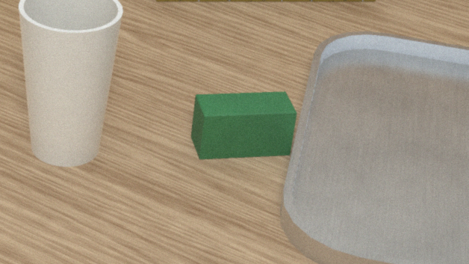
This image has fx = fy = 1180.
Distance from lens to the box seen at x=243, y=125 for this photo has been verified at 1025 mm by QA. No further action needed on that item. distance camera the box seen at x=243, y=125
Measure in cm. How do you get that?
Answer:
Depth ≈ 102.5 cm (as stated)
So the depth is 102.5 cm.
